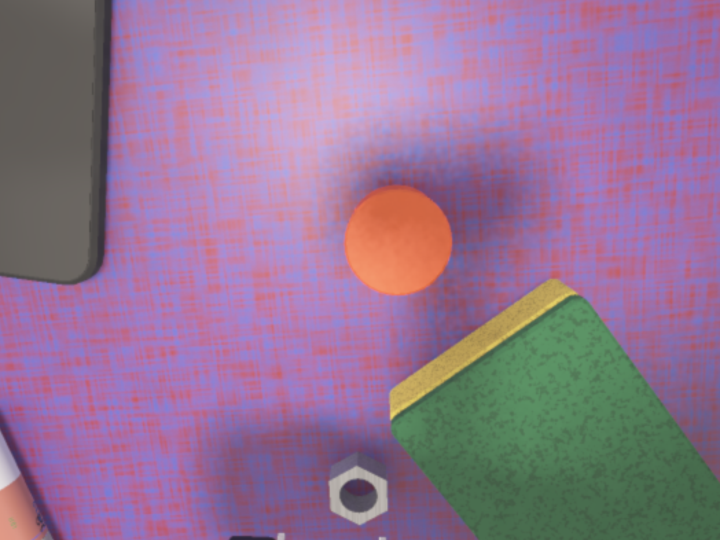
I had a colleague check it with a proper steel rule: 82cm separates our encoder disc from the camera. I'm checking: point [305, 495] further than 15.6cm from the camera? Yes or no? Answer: Yes
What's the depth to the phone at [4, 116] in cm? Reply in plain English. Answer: I'd say 17.8cm.
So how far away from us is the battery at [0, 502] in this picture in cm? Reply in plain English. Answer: Around 19.6cm.
